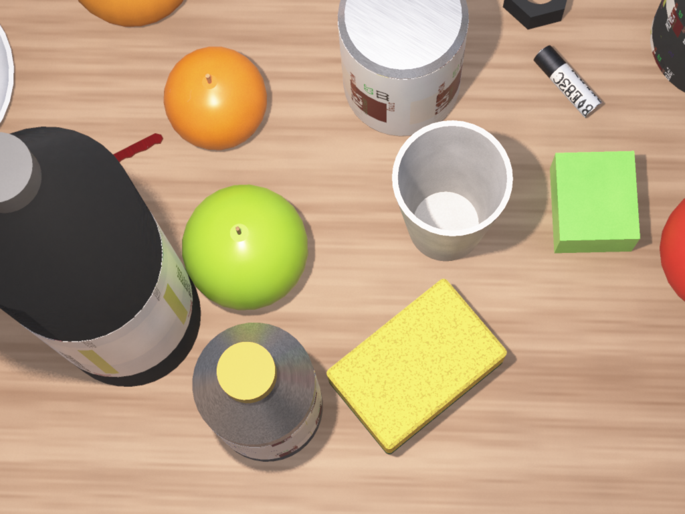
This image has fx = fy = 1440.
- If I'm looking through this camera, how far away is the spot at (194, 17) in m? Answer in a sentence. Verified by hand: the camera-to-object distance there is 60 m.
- 60 m can't be right. It looks like about 0.934 m.
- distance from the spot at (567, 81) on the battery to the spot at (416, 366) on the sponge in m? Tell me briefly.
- About 0.207 m apart.
